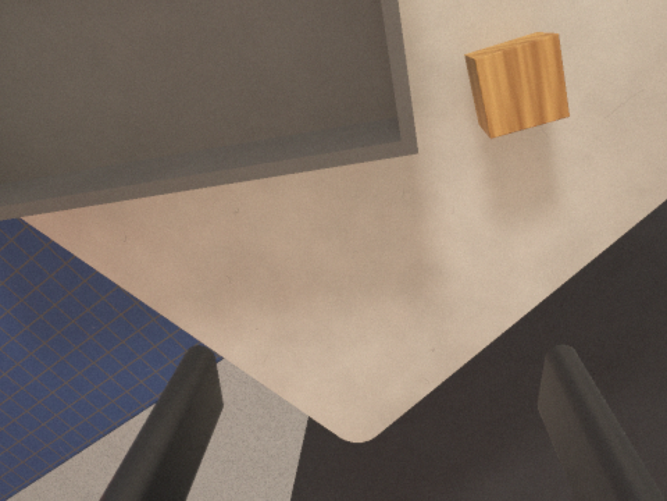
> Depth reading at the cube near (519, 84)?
approx. 19.6 cm
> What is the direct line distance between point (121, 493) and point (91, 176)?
approx. 19.7 cm
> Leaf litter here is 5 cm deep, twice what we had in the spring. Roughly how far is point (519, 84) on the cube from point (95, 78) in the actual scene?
approx. 19.6 cm
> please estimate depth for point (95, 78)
approx. 24.7 cm
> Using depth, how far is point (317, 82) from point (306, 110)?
approx. 1.4 cm
